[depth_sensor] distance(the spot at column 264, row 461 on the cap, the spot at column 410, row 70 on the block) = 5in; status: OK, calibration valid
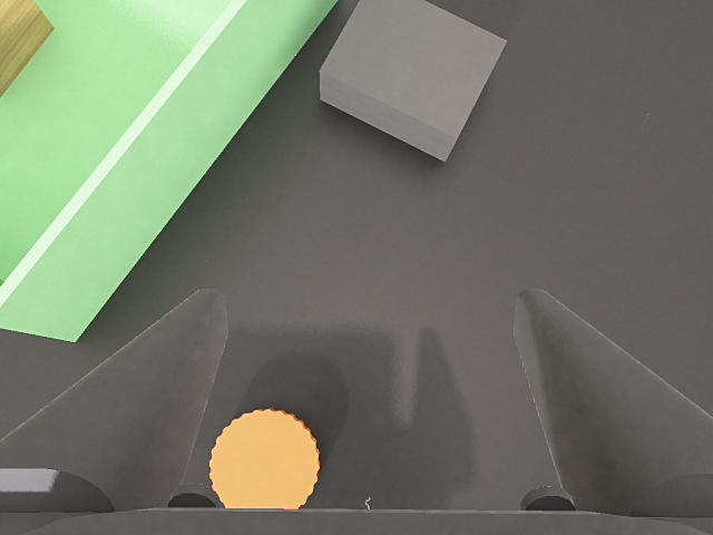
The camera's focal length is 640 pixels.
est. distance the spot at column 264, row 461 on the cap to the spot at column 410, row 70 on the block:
5in
